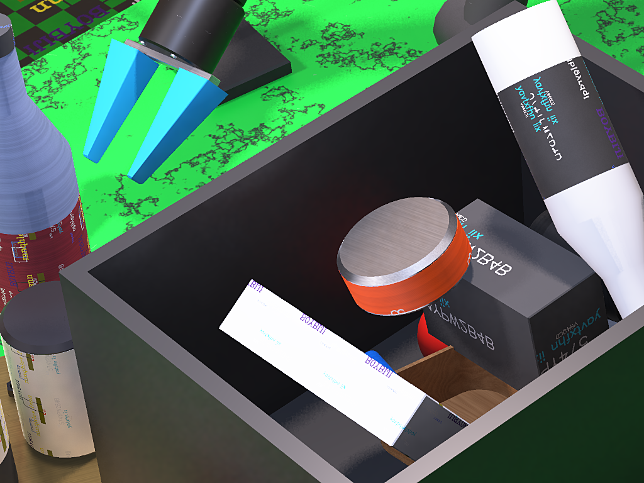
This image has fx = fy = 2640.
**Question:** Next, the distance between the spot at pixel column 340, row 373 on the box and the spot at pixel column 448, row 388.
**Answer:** Straight line: 0.19 m.

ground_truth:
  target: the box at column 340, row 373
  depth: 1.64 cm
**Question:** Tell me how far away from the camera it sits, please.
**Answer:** Roughly 1.64 m. The 1.64 cm figure must have the wrong number or unit.

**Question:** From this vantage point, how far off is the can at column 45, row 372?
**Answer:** It's roughly 1.81 m from the lens.

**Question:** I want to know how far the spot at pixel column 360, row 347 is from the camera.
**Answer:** Estimated at 1.91 m.

